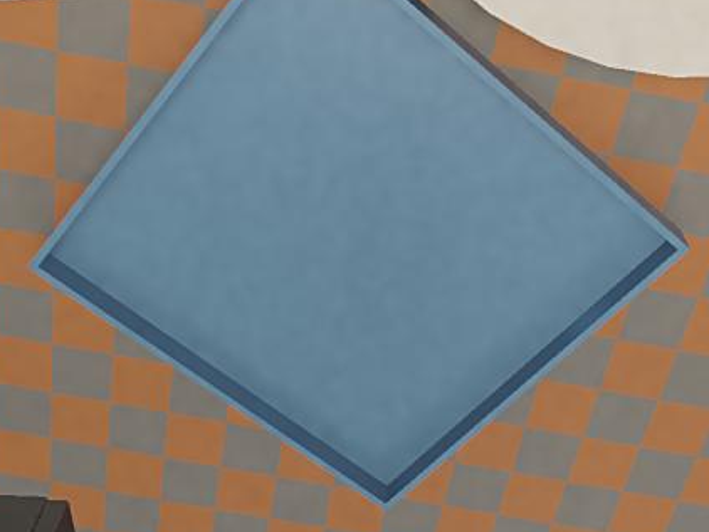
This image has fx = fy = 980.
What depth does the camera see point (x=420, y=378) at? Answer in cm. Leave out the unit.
29.1

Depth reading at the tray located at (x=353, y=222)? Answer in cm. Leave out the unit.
26.9

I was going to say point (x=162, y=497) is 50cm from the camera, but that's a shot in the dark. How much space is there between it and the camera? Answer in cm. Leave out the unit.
32.6

